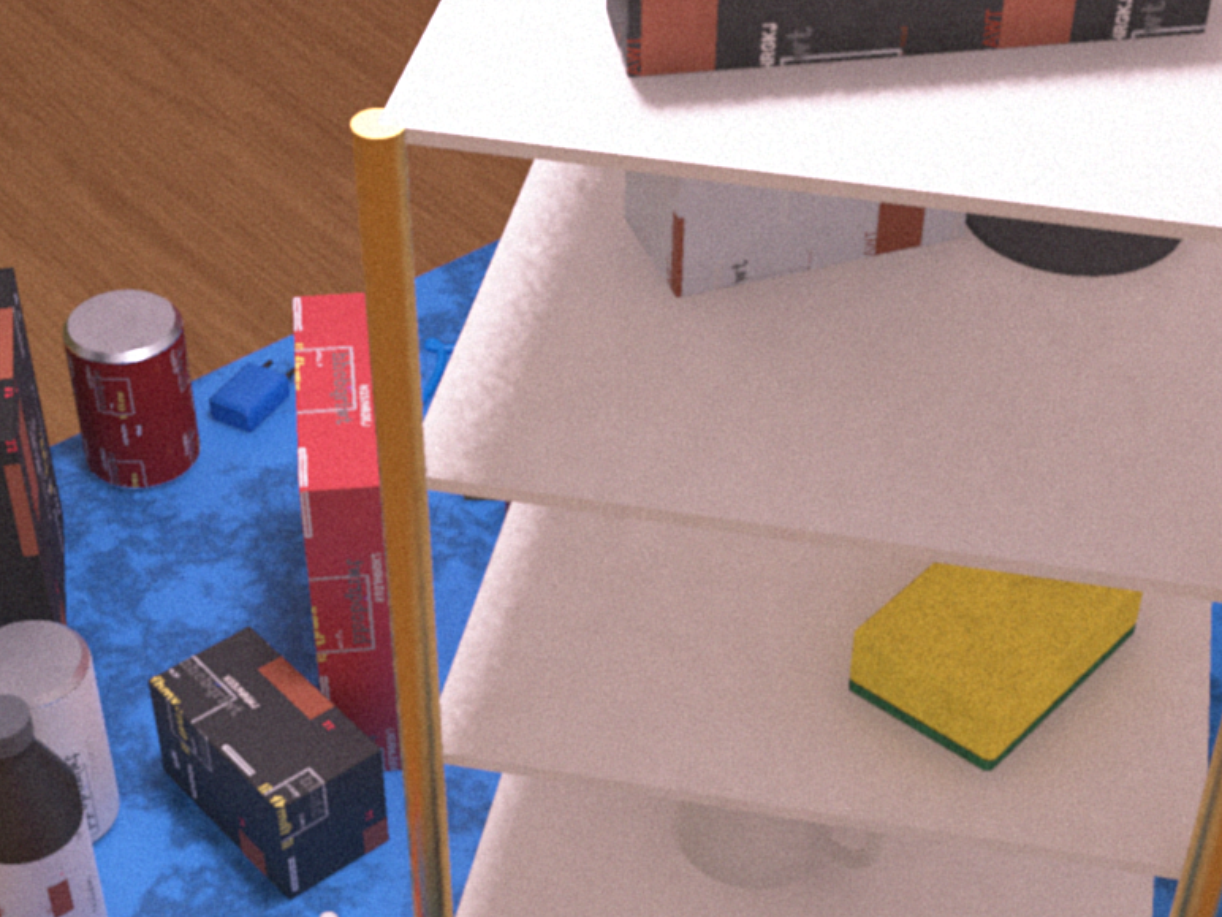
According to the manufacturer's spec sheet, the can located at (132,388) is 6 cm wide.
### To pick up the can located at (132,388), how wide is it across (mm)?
60

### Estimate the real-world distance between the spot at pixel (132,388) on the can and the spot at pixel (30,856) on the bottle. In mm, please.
335

